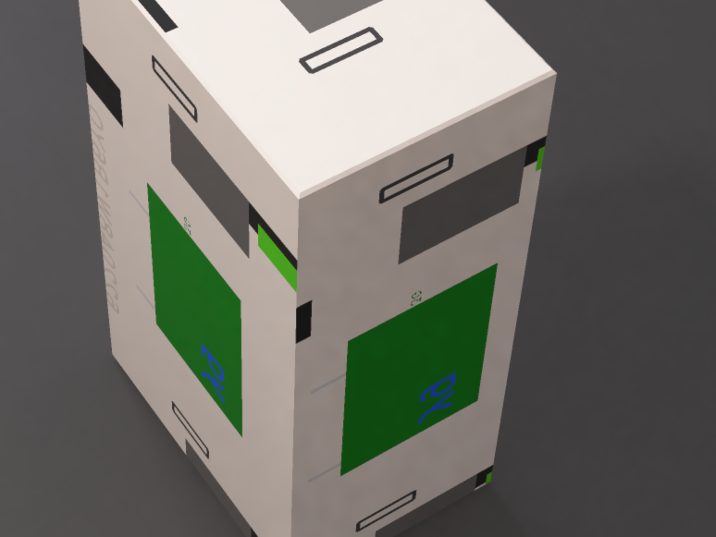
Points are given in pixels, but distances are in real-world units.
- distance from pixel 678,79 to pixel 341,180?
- about 0.268 m
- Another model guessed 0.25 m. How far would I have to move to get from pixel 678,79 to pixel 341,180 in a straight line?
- about 0.268 m
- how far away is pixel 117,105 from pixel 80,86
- about 0.168 m
